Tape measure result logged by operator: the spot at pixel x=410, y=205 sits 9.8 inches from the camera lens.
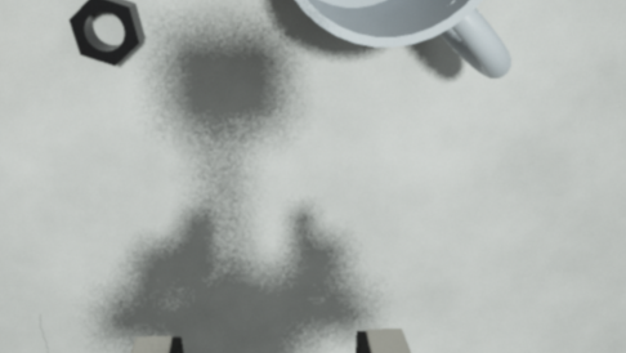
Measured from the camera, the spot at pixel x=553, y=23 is 8.8 inches away.
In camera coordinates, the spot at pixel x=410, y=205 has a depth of 9.8 inches.
